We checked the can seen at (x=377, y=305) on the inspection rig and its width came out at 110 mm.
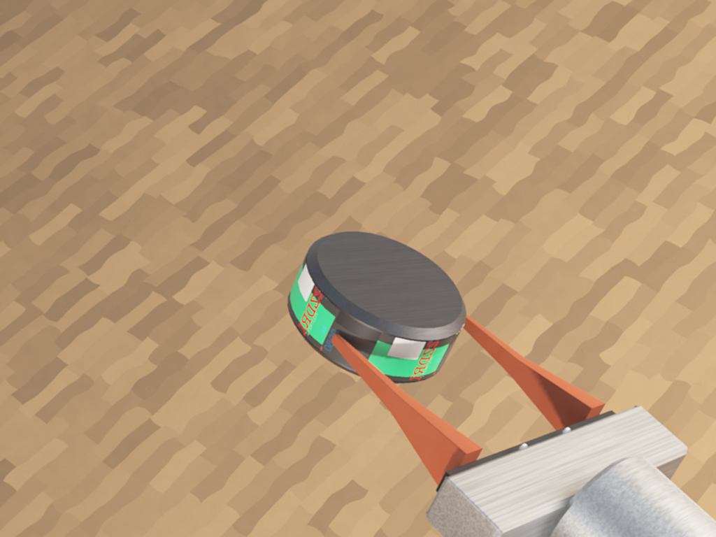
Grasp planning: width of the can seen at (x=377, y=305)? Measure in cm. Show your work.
Actual size ≈ 11.0 cm (your figure)
So the width is 11.0 cm.
